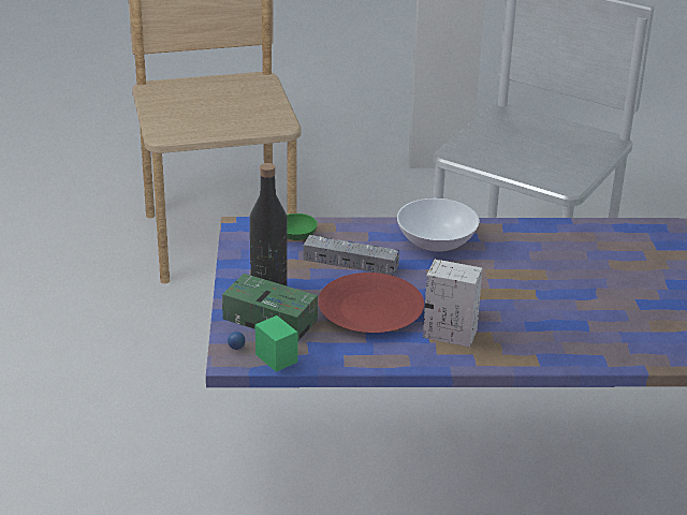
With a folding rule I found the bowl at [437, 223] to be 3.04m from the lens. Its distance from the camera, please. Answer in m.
The stated value is 3.04m.
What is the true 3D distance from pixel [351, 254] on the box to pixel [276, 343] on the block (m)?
I get 0.4m.
